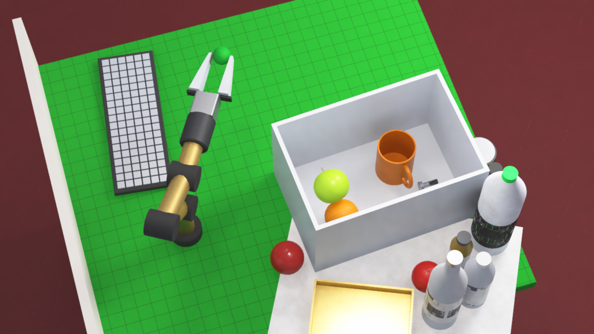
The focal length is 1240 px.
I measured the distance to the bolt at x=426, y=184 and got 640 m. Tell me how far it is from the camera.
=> I think there's been a mix-up: it looks like 2.74 m, not 640 m.
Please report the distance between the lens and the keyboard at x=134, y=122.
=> 2.82 m
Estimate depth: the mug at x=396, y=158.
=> 2.78 m
